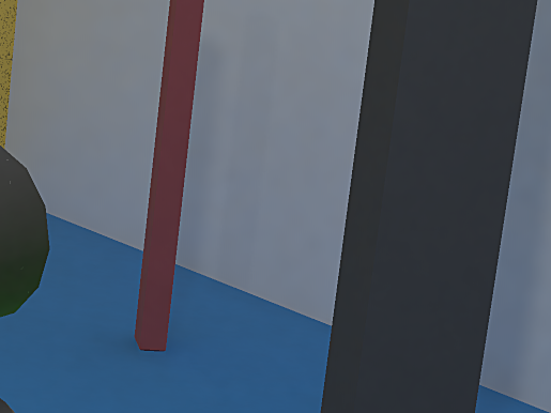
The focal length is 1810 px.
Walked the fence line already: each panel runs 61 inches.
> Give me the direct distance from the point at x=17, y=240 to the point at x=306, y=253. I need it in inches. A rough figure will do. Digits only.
108
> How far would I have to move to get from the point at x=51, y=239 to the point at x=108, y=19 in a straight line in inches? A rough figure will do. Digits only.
20
